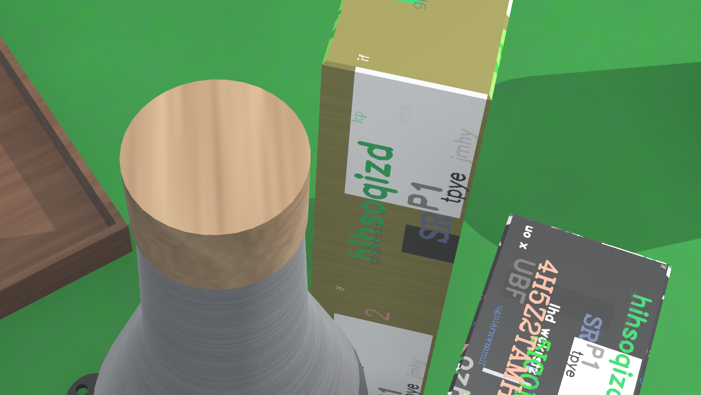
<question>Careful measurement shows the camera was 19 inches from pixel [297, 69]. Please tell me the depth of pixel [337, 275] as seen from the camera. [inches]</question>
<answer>13.4 inches</answer>
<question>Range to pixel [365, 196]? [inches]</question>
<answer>12.1 inches</answer>
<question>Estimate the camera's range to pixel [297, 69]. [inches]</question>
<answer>19 inches</answer>
